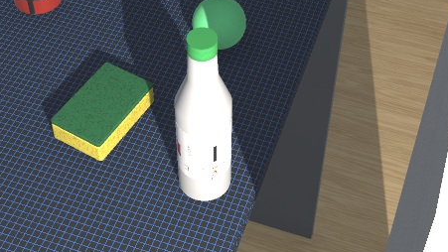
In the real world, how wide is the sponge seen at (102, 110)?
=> 7.8 centimeters
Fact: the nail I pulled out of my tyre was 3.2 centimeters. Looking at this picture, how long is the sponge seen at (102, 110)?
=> 11.5 centimeters
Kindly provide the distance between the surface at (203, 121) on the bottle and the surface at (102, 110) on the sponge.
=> 19.2 centimeters
